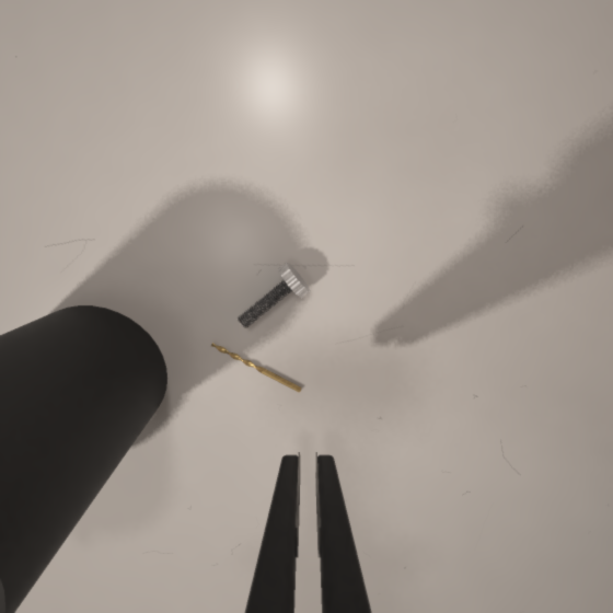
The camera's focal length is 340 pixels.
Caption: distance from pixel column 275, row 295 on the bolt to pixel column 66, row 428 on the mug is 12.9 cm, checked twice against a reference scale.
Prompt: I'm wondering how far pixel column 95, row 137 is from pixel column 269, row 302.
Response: 14.8 cm.

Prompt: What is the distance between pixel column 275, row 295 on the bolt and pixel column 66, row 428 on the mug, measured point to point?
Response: 12.9 cm.

